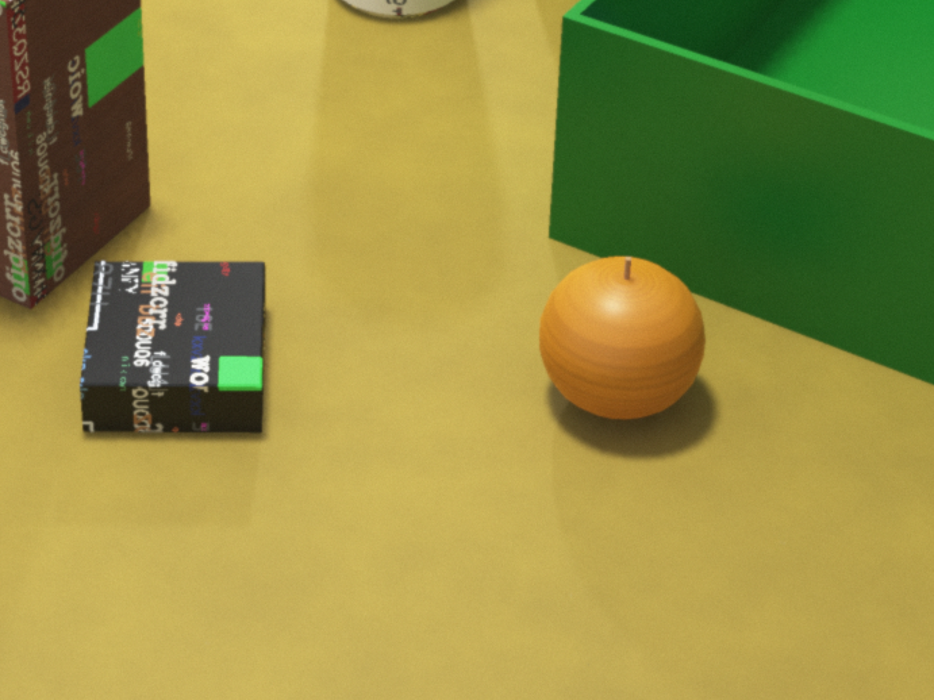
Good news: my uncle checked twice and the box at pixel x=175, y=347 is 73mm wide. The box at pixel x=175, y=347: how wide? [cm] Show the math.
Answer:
True size = 7.3 cm (from the question)
Answer: 7.3 cm
